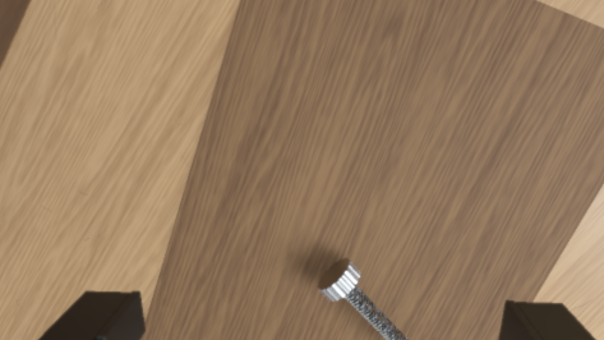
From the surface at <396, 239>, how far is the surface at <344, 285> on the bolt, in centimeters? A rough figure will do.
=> 4 cm
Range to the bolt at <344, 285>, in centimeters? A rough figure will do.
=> 22 cm
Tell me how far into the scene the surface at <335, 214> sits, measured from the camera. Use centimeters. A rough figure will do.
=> 23 cm
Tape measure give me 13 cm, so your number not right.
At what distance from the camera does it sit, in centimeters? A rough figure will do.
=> 13 cm
